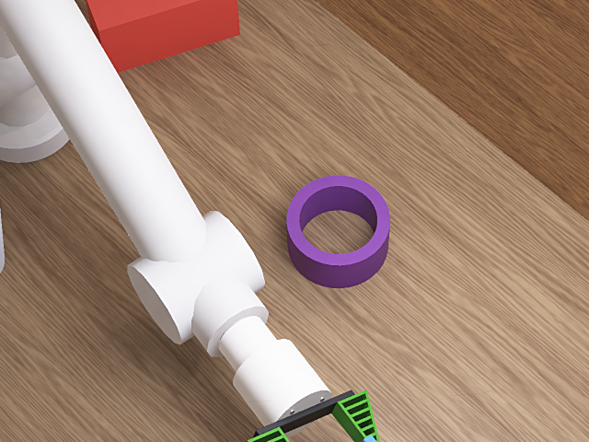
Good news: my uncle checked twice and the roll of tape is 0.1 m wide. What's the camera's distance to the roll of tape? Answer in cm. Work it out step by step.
Physical size ≈ 10.0 cm (as stated)
Endpoints: (287, 231), (388, 231)
Size in the image = 388 - 287 = 101 px
Focal length ≈ 1640 px
Distance from the camera = focal length · physical size / size in the image = 1640 · 10.0 / 101 = 162.4 cm
